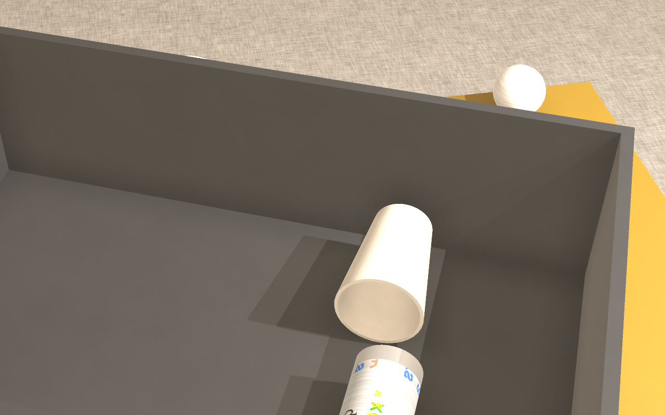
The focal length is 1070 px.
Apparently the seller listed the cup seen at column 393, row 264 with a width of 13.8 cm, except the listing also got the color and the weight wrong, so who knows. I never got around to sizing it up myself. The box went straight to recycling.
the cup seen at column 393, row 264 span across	6.7 cm
